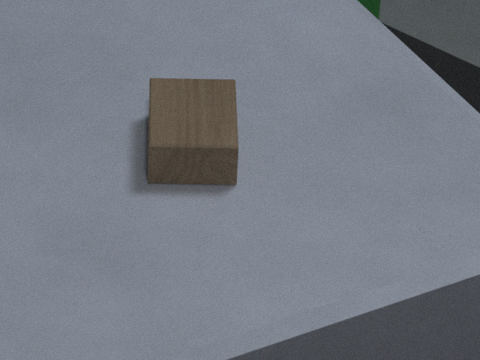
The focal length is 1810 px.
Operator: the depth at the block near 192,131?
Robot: The block near 192,131 sits about 0.681 meters away.
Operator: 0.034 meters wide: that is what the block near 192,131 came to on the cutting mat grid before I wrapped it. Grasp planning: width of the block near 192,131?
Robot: 0.034 meters
